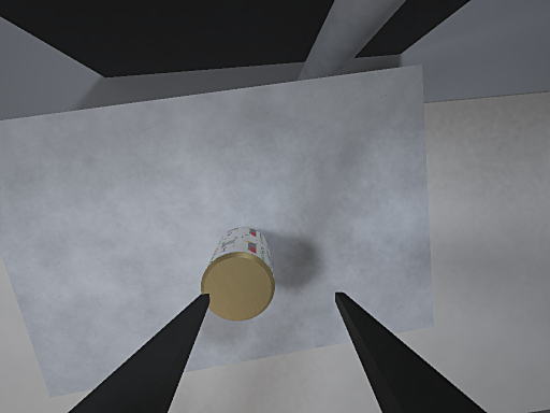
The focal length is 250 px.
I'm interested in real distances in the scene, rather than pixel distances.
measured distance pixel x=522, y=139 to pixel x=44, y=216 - 66 cm
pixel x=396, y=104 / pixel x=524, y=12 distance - 133 cm
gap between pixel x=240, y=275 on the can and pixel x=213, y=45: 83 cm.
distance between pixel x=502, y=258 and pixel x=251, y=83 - 96 cm
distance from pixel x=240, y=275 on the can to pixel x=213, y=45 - 83 cm
